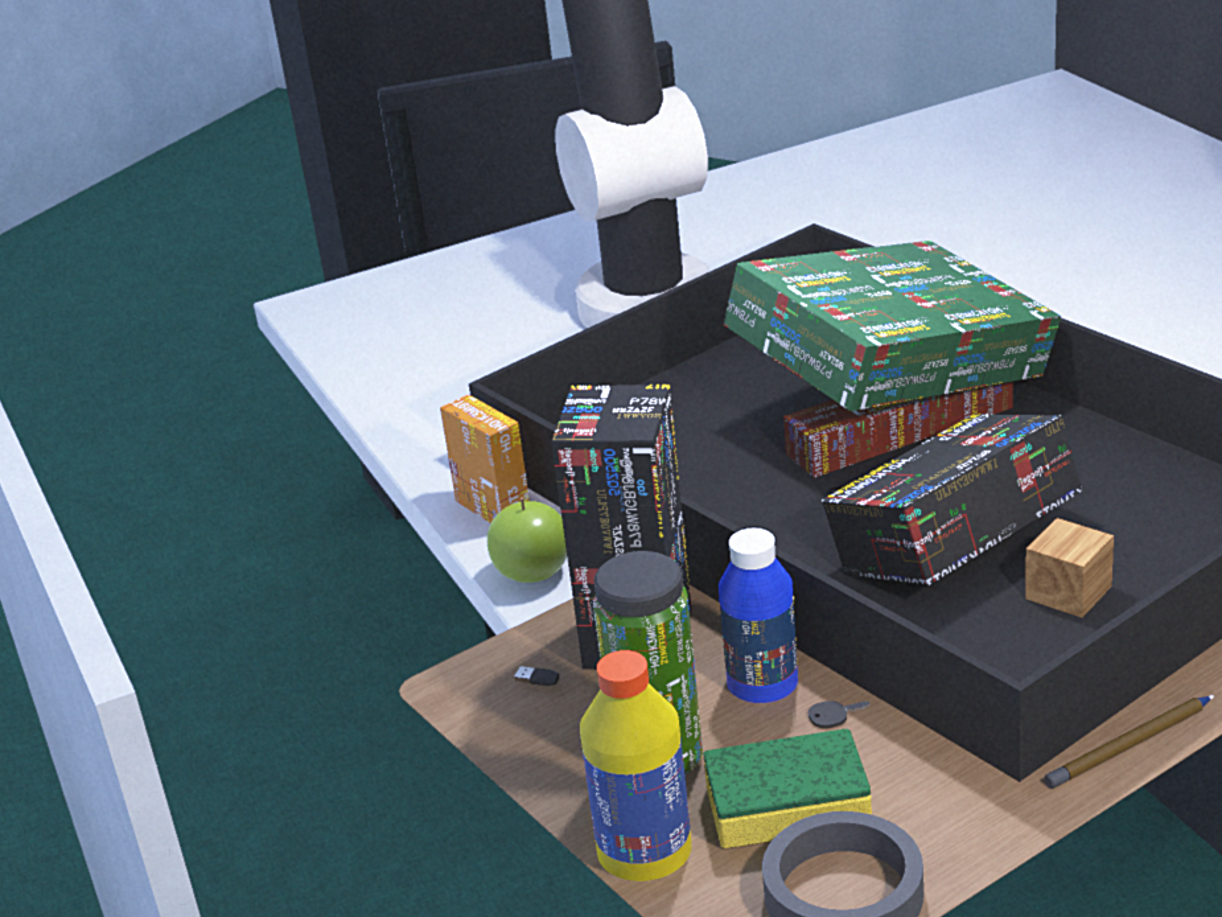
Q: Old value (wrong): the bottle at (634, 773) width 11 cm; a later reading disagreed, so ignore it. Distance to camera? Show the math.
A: Actual span: about 5.9 cm
Edge pixels: (586, 771), (681, 760)
Span in pixels = sqrt((681 - 586)^2 + (771 - 760)^2) = 96 px
Focal length: about 1980 px
Depth = focal length * actual span / span in pixels = 1980 * 5.9 / 96 = 121.7 cm
